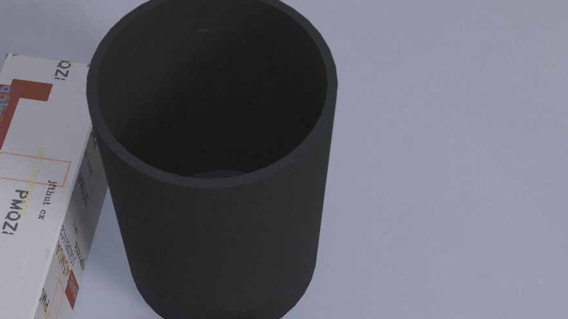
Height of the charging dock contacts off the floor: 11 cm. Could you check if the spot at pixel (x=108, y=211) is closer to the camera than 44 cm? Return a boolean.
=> True
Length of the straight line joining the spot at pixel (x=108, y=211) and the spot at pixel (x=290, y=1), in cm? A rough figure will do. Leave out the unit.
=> 13
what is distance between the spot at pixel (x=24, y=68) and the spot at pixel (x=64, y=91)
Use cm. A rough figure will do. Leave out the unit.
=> 2
